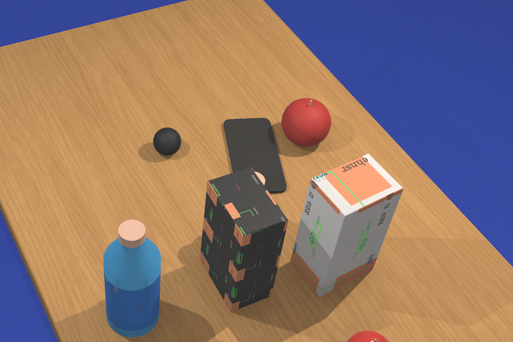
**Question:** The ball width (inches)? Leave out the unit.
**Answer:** 1.6

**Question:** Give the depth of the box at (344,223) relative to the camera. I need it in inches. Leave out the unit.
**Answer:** 35.6

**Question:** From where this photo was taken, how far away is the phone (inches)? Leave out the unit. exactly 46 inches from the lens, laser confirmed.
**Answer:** 46

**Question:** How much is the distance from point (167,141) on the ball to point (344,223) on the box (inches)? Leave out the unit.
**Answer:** 13.3

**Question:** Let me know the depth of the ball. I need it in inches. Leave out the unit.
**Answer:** 44.5

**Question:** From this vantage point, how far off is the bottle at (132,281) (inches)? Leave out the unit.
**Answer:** 33.8

